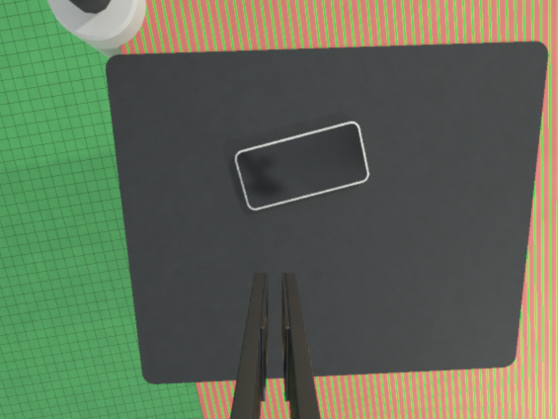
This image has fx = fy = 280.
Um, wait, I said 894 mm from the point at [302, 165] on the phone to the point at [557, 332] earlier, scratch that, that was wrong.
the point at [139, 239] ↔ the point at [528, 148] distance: 468 mm
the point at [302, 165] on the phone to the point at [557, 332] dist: 400 mm
